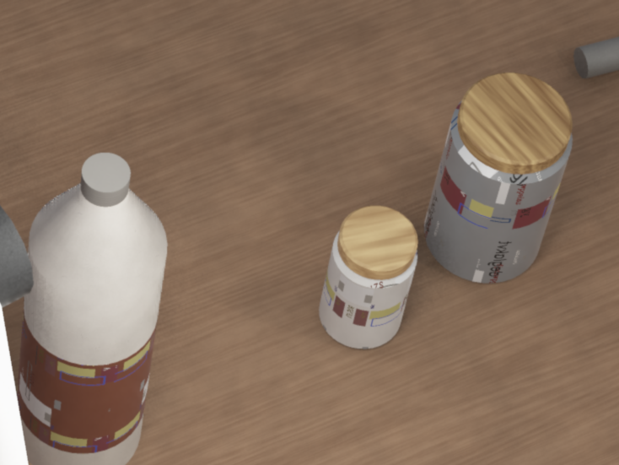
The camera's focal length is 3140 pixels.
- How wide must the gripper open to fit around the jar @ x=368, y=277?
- Approximately 0.06 meters.
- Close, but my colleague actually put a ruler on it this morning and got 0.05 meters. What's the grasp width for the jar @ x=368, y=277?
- 0.05 meters.
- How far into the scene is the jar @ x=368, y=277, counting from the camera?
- Approximately 1.86 meters.
